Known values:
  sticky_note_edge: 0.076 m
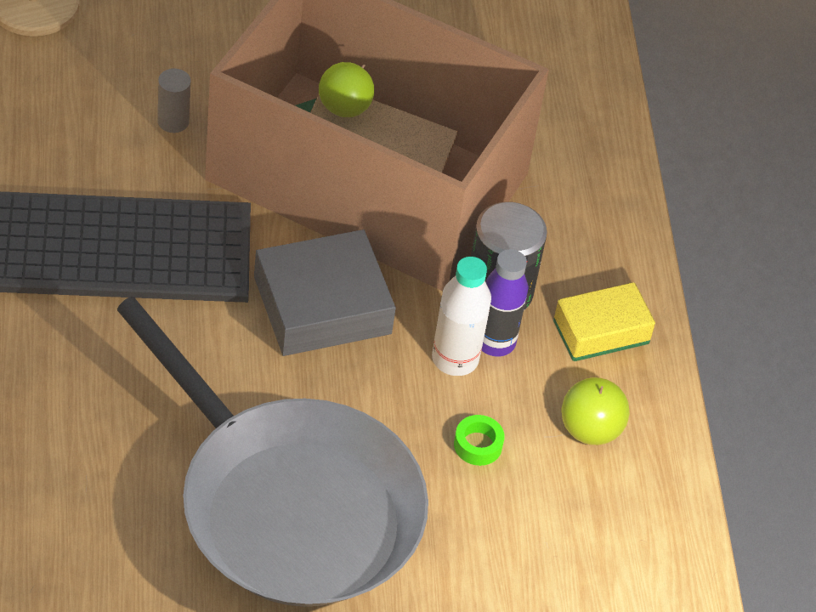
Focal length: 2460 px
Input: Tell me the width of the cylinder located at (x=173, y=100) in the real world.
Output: 0.03 m
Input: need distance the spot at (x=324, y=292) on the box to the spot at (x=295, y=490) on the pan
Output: 0.23 m
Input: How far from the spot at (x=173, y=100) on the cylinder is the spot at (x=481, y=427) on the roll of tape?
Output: 0.51 m
